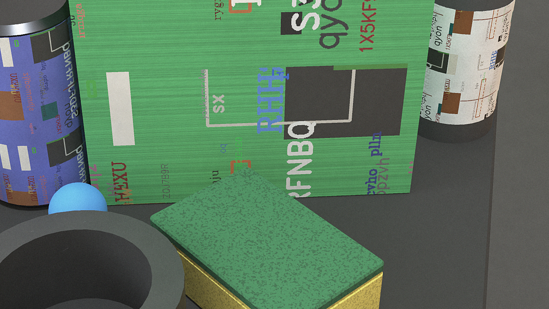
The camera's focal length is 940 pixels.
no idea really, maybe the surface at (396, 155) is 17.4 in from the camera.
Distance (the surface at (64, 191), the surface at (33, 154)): 1.2 in
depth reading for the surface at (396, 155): 22 in
